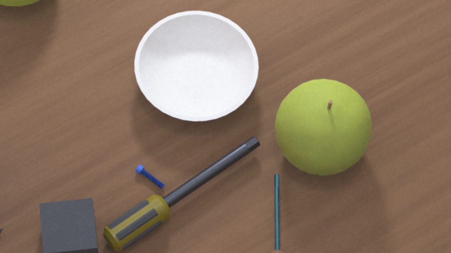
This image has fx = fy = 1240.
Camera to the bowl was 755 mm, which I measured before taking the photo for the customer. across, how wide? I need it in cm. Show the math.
Distance ≈ 75.5 cm, as given
Edges: (135, 58), (257, 73)
Span in the image = √((257 - 135)² + (73 - 58)²) = 123 px
Real span = distance · span in the image / focal length = 75.5 · 123 / 1240 = 7.5 cm
